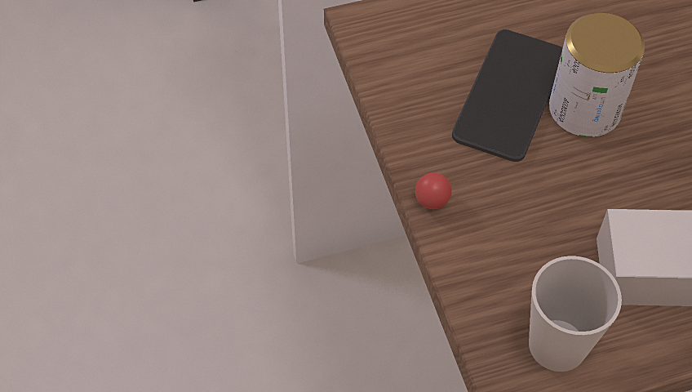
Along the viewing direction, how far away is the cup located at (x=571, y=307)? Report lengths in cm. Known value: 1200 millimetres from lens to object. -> 120 cm.
